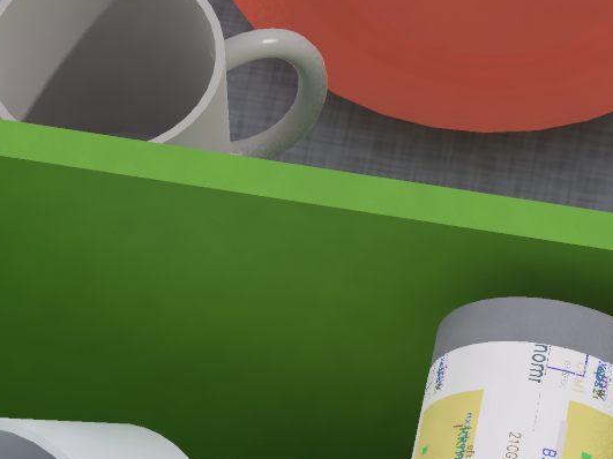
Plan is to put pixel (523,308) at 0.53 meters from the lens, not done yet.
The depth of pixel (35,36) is 1.6 meters.
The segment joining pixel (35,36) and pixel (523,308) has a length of 0.28 meters.
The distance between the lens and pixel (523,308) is 1.39 meters.
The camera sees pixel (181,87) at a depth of 1.63 meters.
